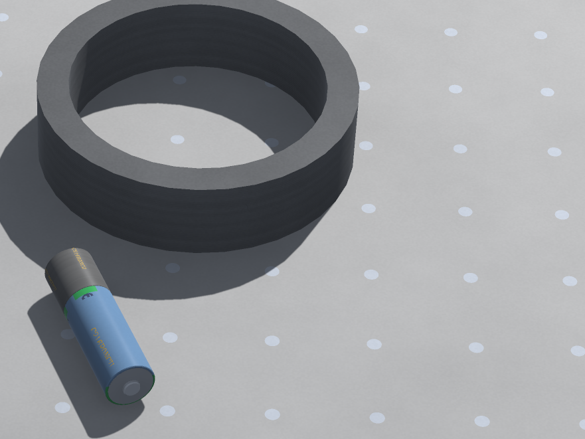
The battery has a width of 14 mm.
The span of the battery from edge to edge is 14 mm.
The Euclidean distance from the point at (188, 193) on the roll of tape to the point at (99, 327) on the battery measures 52 mm.
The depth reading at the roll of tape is 753 mm.
